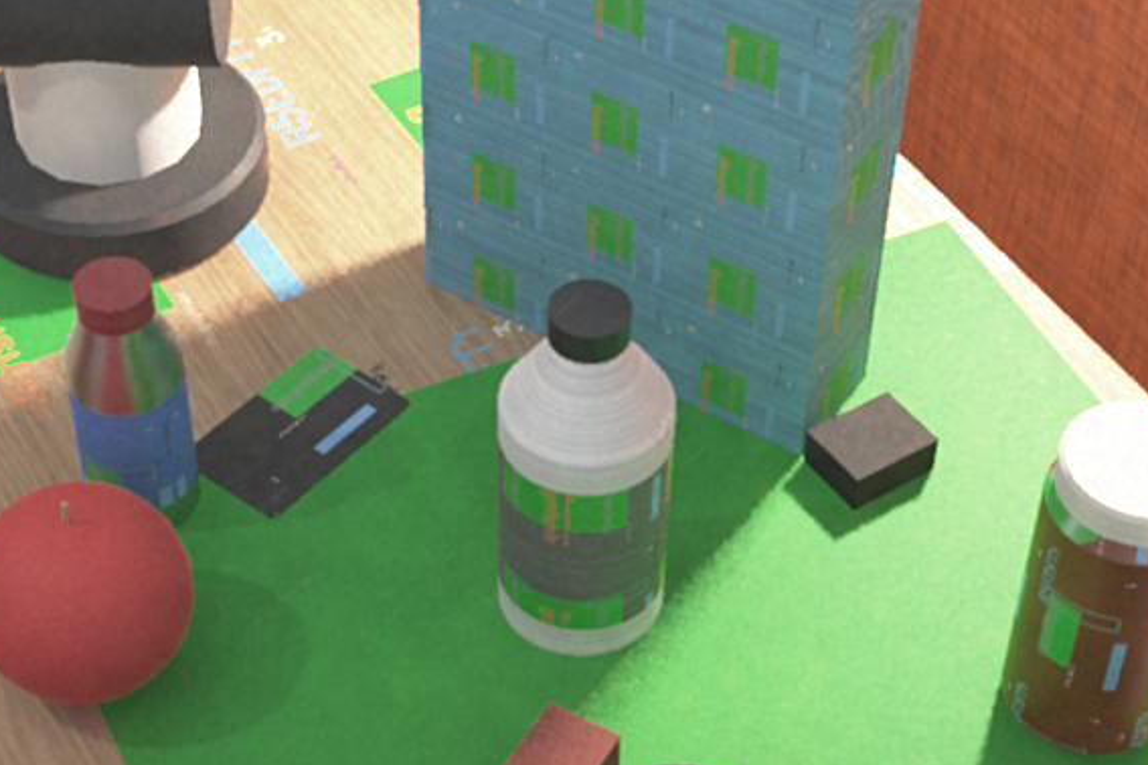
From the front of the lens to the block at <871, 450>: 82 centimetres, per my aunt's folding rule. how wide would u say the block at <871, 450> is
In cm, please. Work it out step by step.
Depth = 82.0 cm (as stated)
Edge pixels: (821, 475), (922, 424)
Apparent size = √((922 − 821)² + (475 − 424)²) = 113 px
Focal length ≈ 2650 px
Real size = depth × apparent size / focal length = 82.0 × 113 / 2650 = 3.5 cm
